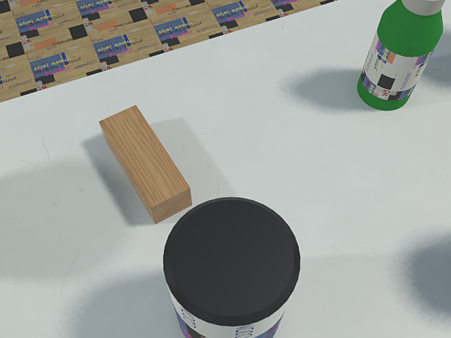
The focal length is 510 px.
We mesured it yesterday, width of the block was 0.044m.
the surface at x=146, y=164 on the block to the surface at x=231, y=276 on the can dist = 0.19m
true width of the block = 0.044m
